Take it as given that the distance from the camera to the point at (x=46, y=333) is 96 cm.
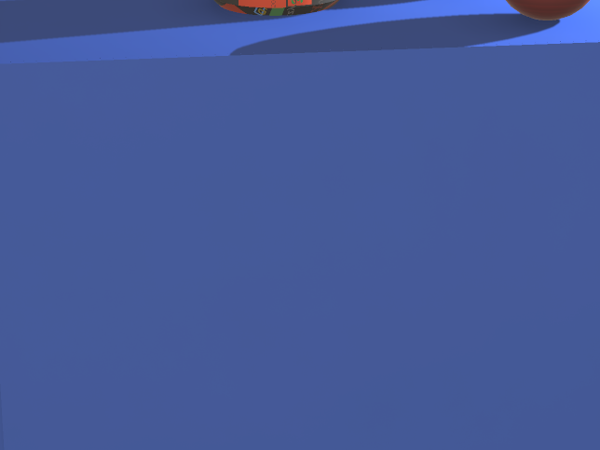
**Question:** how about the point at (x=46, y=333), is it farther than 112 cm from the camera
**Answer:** No

